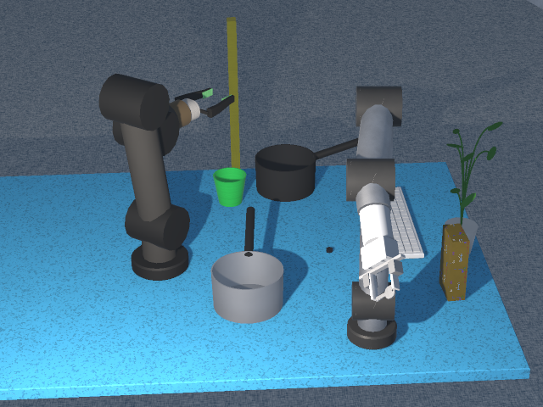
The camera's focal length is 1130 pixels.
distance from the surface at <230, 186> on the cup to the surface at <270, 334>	0.6m
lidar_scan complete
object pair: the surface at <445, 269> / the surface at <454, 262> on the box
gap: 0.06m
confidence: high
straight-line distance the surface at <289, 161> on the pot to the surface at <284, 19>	3.52m
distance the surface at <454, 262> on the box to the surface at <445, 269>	0.06m
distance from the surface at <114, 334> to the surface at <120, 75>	0.58m
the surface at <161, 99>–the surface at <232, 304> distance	0.48m
